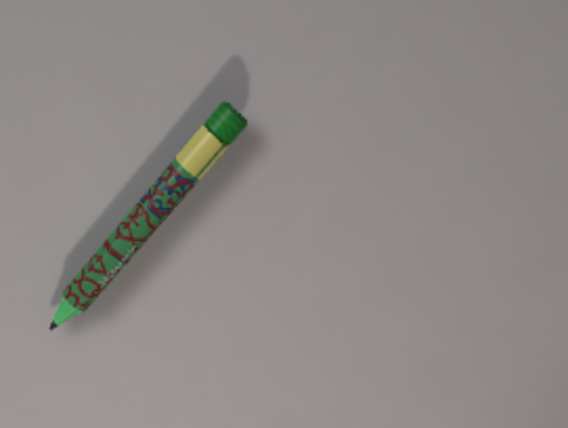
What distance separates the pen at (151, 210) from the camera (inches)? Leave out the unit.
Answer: 7.1
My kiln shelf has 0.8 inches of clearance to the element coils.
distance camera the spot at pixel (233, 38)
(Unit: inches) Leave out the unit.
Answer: 7.1
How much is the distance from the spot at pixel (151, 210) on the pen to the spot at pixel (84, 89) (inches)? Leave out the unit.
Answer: 1.5
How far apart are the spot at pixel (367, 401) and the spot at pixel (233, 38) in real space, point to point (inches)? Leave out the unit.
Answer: 5.3
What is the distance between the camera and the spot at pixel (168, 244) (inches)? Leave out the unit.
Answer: 7.6
